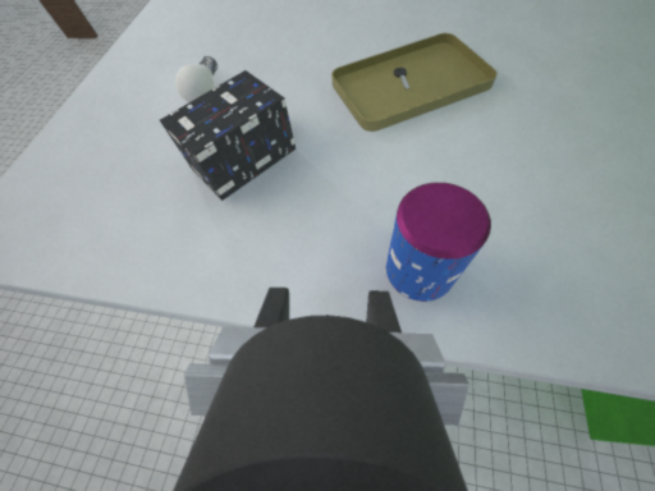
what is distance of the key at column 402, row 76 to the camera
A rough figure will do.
About 0.5 m
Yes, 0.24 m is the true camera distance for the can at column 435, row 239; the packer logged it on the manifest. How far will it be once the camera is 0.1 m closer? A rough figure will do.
0.14 m
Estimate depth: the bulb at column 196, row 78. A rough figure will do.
About 0.46 m
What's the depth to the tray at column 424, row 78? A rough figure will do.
About 0.49 m
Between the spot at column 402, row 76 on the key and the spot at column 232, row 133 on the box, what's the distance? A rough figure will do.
About 0.3 m
